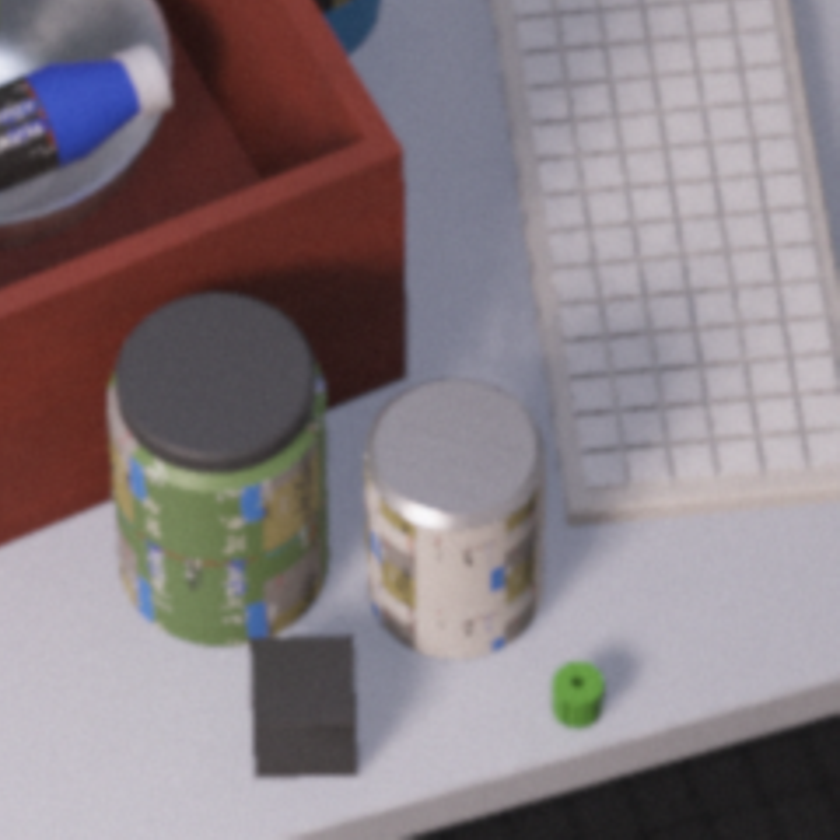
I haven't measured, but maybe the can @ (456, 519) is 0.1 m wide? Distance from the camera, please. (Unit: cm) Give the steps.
Physical size ≈ 7.2 cm
Endpoints: (369, 519), (544, 519)
Size in the image = 544 - 369 = 175 px
Focal length ≈ 8630 px
Depth = focal length × physical size / size in the image = 8630 × 7.2 / 175 = 355.1 cm
